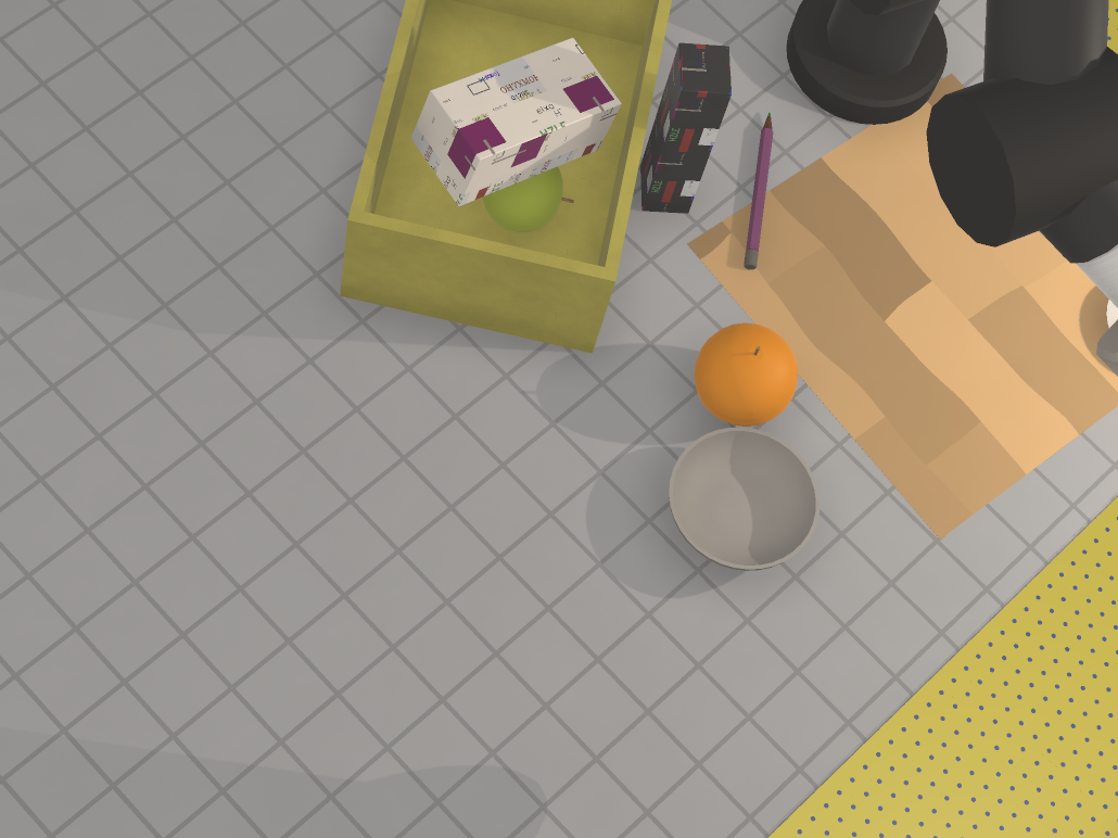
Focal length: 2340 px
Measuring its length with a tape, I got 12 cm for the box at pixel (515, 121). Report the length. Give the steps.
Actual size: about 12.0 cm (given)
There's nothing to calculate: the length is 12.0 cm.
